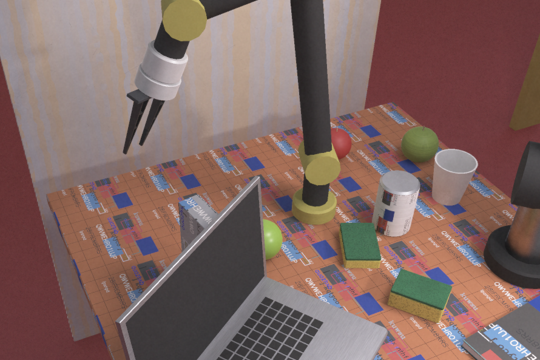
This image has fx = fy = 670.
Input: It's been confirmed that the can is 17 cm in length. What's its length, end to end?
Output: 17 cm
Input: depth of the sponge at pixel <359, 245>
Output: Roughly 167 cm
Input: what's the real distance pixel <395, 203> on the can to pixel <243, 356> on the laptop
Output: Roughly 56 cm
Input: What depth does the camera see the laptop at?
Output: Roughly 144 cm
